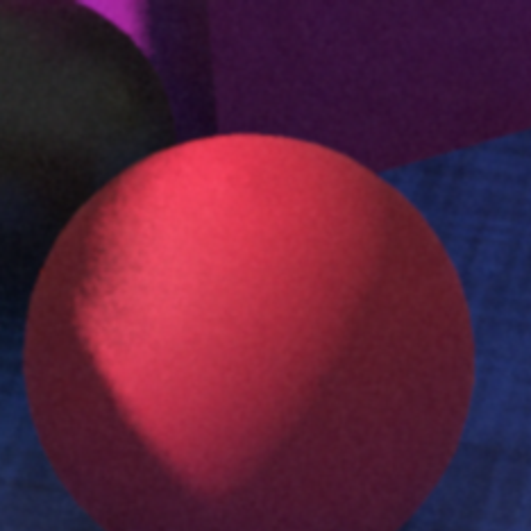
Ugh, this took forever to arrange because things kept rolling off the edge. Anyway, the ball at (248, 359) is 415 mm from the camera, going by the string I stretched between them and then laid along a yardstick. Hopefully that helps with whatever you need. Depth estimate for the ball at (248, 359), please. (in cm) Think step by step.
Distance from the camera = 41.5 cm (as stated)
So the depth is 41.5 cm.
